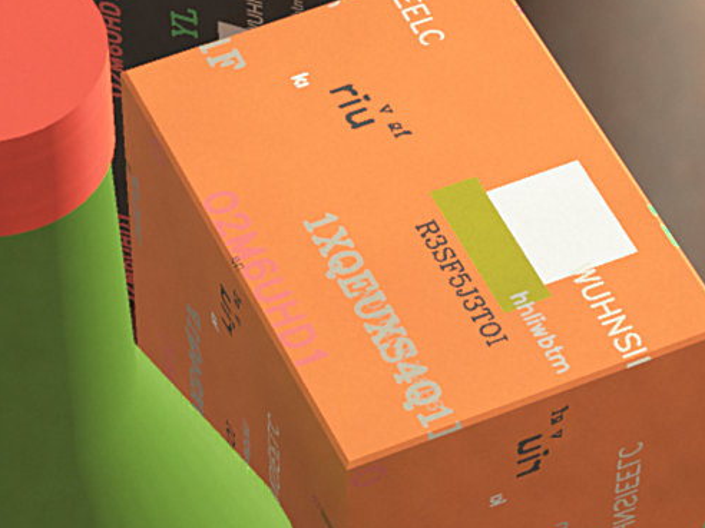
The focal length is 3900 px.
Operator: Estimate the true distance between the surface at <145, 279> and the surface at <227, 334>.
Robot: 4.6 cm
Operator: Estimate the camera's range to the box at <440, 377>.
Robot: 60.4 cm
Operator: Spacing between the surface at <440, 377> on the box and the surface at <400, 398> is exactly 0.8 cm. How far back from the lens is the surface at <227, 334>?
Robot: 67.5 cm
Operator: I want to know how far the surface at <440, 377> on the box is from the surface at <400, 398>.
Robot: 0.8 cm
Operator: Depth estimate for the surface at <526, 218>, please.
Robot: 66.3 cm
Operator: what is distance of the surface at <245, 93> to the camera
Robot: 68.1 cm
